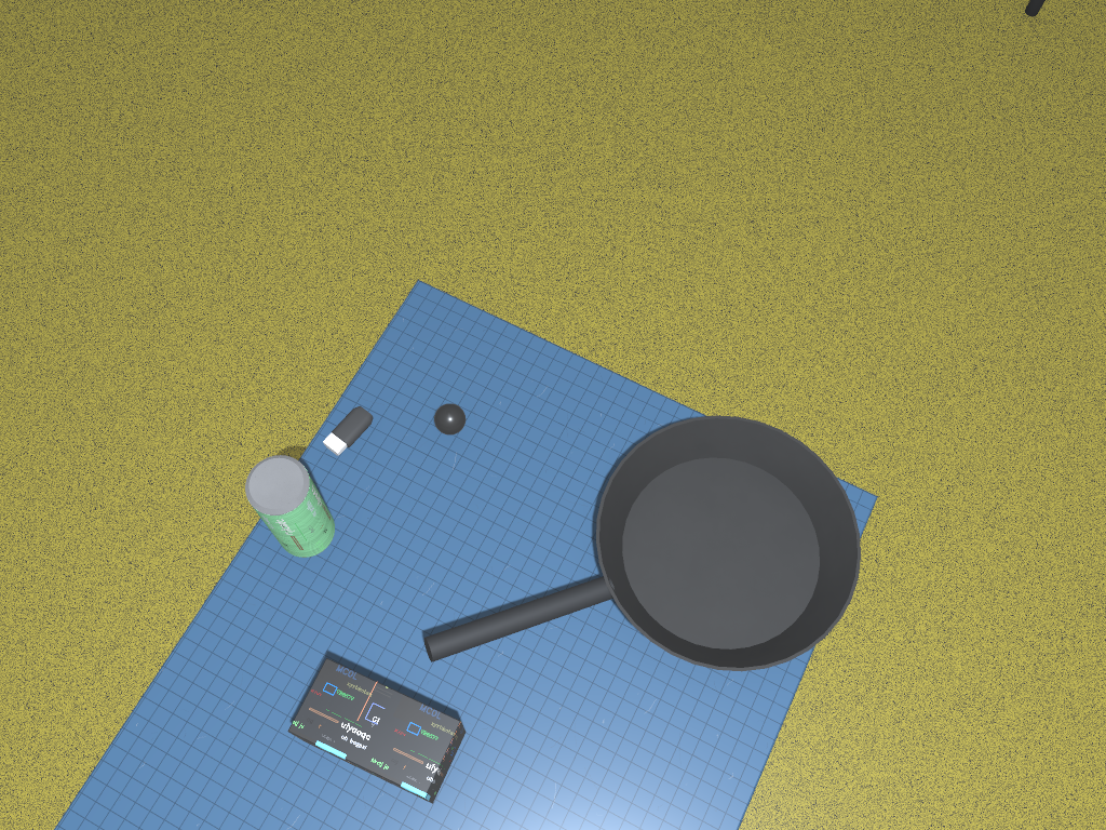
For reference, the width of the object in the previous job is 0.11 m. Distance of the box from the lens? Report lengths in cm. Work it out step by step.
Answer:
Physical size: about 6.6 cm
Opposite edges: (360, 767), (397, 690)
Size in the image = sqrt((397 - 360)^2 + (767 - 690)^2) = 85 px
Focal length: about 1070 px
Distance from the camera = focal length * physical size / size in the image = 1070 * 6.6 / 85 = 83.1 cm
